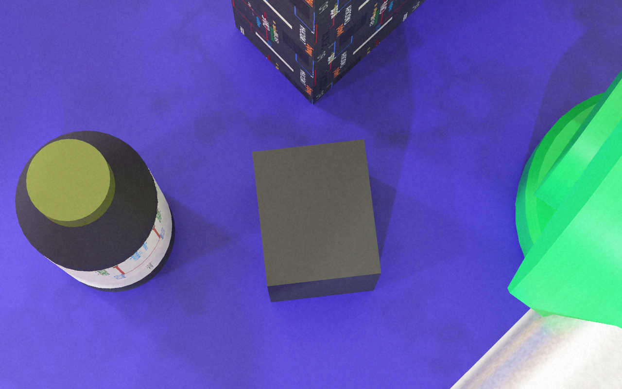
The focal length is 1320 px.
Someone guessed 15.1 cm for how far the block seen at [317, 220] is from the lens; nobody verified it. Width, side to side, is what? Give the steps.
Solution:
Depth ≈ 53.1 cm
Opposite edges: (260, 227), (373, 214)
Span in pixels = sqrt((373 - 260)^2 + (227 - 214)^2) = 114 px
Real span = depth * span in pixels / focal length = 53.1 * 114 / 1320 = 4.6 cm
